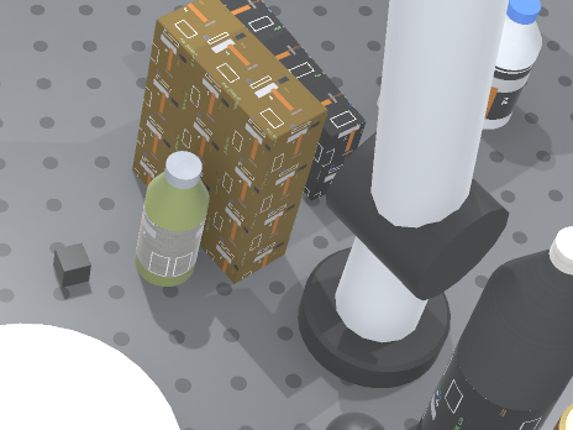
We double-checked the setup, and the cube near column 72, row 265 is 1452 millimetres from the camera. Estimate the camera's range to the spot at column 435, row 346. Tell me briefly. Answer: The camera is 1456 millimetres from the spot at column 435, row 346.
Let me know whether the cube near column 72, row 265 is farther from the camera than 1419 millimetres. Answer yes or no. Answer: Yes
